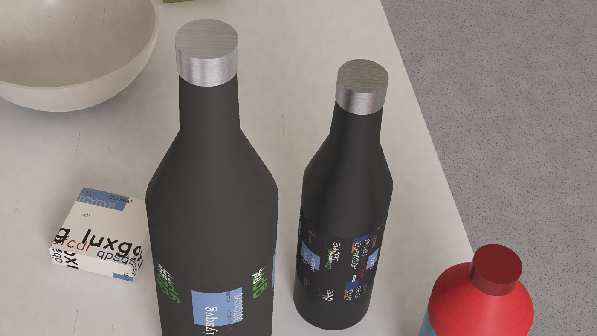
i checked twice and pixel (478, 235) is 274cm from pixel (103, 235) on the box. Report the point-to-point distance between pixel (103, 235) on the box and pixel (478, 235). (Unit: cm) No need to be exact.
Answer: 274cm
